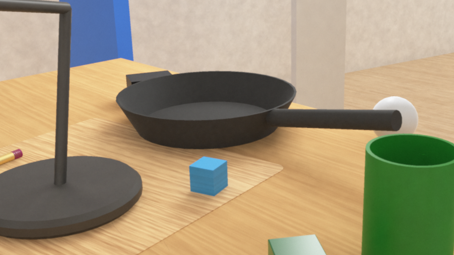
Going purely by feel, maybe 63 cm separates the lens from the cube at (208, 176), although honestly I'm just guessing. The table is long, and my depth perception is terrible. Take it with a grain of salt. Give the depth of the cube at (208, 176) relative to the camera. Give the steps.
True span ≈ 3.9 cm
Edges: (189, 176), (227, 176)
Span in pixels = 227 - 189 = 38 px
Focal length ≈ 600 px
Depth = focal length · true span / span in pixels = 600 · 3.9 / 38 = 61.6 cm
